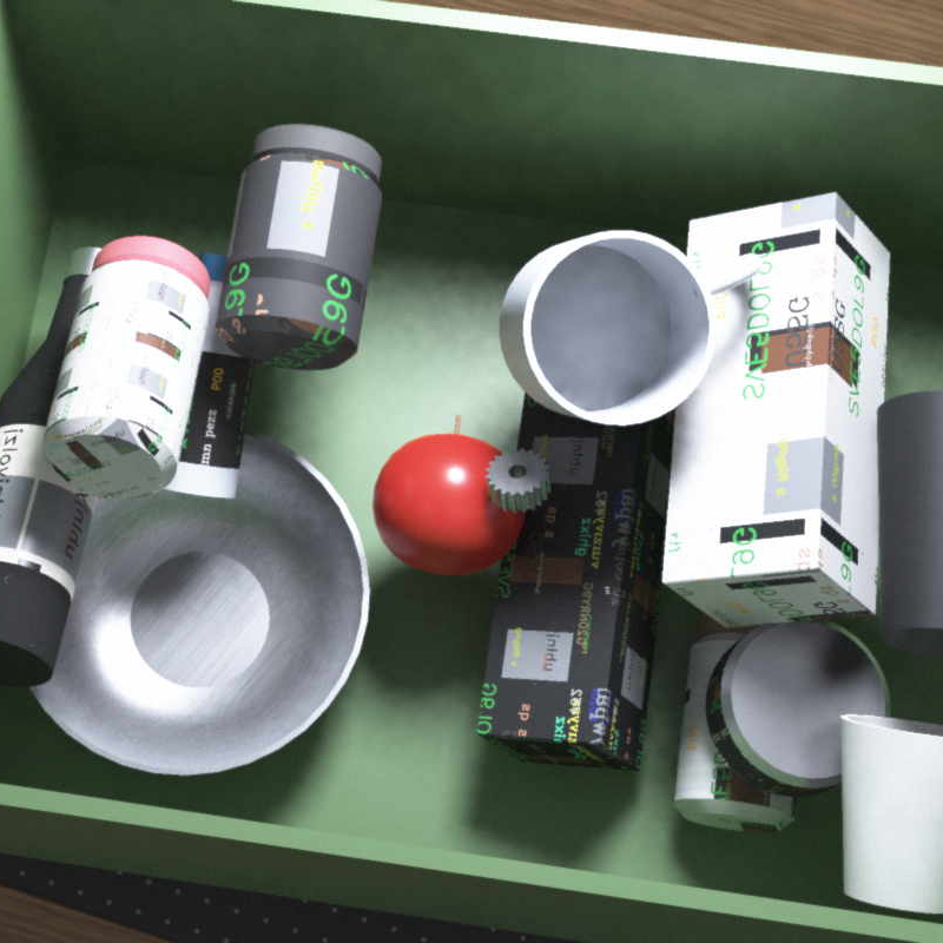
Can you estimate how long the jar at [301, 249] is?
About 11.9 cm.
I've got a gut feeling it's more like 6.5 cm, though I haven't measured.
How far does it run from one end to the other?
11.9 cm, roughly.
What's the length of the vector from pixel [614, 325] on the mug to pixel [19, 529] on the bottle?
Straight line: 31.2 cm.
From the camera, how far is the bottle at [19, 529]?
Depth: 110.8 cm.
